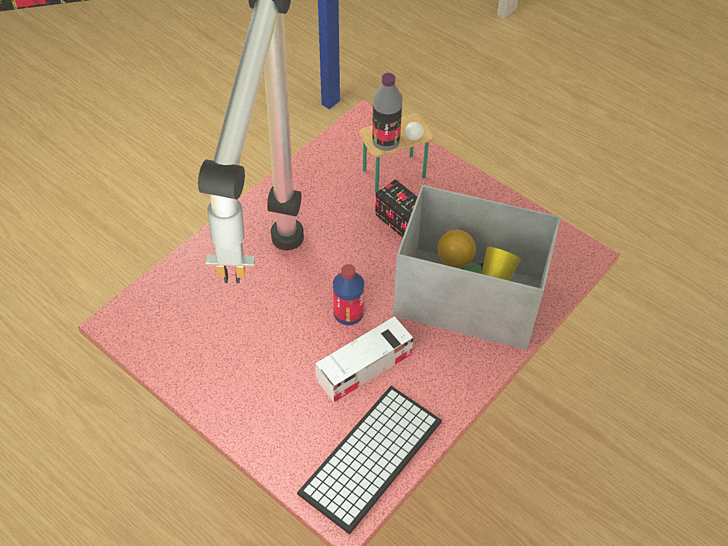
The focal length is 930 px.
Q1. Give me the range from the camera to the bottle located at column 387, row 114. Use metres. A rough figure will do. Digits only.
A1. 2.1

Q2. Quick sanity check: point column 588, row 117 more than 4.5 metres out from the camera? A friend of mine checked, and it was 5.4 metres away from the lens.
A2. yes

